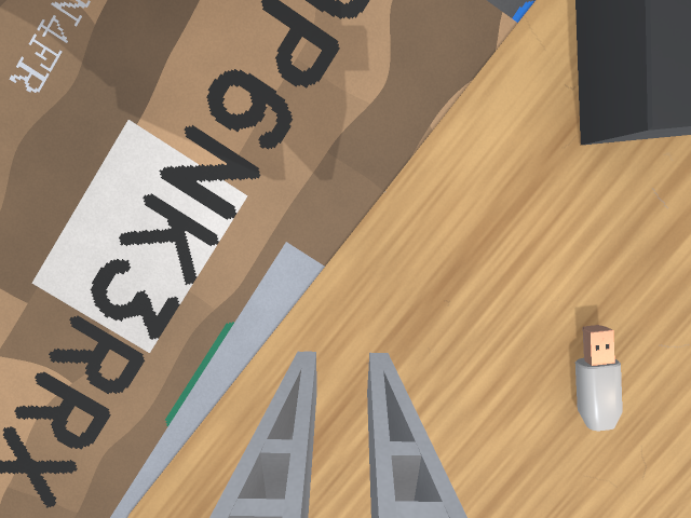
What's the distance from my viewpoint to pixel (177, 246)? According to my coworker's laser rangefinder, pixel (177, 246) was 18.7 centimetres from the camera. 18.7 centimetres
